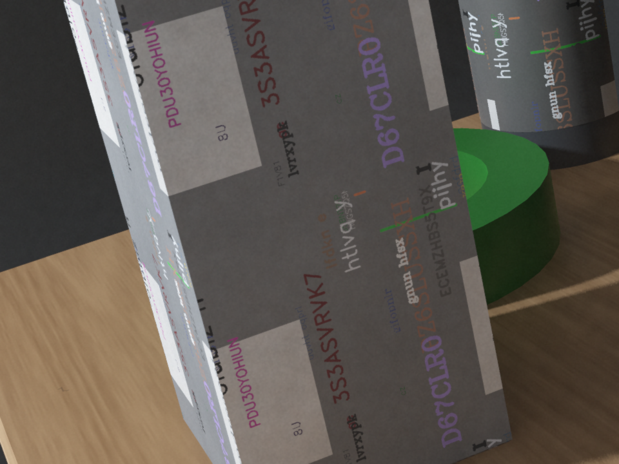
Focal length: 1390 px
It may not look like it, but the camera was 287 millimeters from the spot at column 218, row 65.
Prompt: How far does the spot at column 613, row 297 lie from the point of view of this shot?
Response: 399 millimeters

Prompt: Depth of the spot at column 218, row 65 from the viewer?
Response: 287 millimeters

